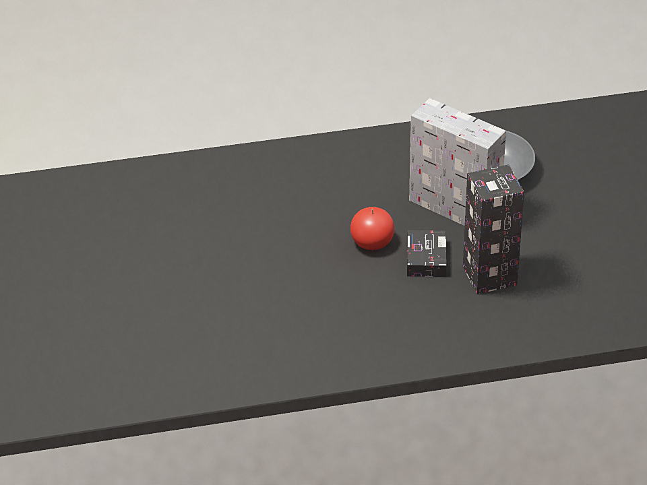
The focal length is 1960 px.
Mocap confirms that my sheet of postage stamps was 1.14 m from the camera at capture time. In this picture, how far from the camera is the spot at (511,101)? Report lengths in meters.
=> 4.96 m
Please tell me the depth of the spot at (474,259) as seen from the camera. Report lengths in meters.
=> 3.2 m
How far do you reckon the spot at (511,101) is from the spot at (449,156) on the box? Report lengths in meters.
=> 1.72 m
